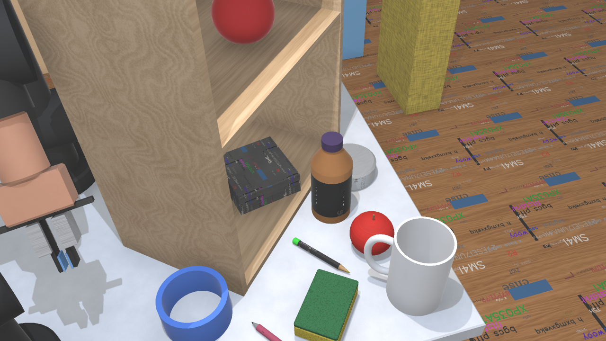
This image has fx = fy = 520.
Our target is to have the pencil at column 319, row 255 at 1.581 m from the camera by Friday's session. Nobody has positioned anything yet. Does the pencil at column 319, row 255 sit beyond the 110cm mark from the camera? no
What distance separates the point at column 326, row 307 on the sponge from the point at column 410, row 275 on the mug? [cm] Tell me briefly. Straight line: 11.6cm.
